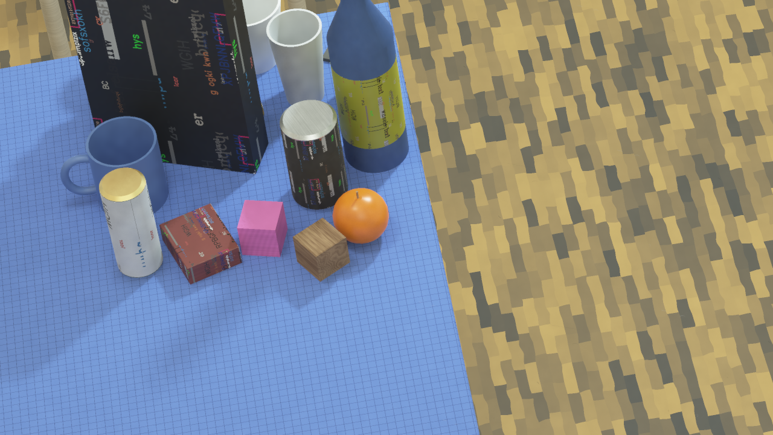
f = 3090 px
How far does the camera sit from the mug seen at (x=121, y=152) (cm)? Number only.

363

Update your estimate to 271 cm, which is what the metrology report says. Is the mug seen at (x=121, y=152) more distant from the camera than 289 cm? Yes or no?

no

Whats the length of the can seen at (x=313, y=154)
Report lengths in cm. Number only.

10

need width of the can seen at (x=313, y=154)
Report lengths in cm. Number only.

5

